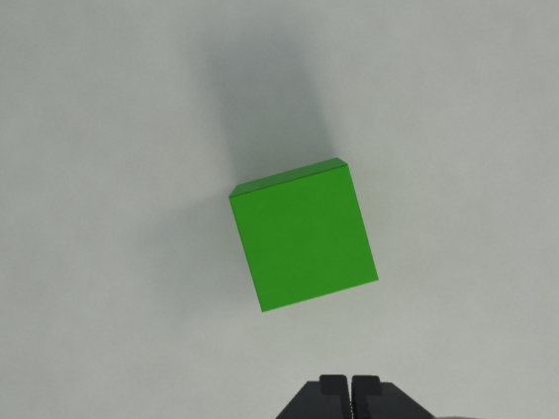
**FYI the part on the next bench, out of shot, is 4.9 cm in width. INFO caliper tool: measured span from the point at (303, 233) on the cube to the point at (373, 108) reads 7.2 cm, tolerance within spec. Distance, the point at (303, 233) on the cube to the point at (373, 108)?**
7.2 cm

